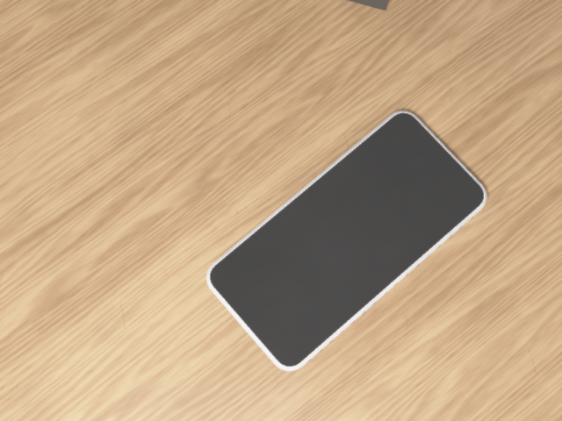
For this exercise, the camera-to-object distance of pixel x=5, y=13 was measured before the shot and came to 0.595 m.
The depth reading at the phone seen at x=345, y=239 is 0.552 m.
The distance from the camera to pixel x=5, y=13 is 0.595 m.
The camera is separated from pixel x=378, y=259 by 0.549 m.
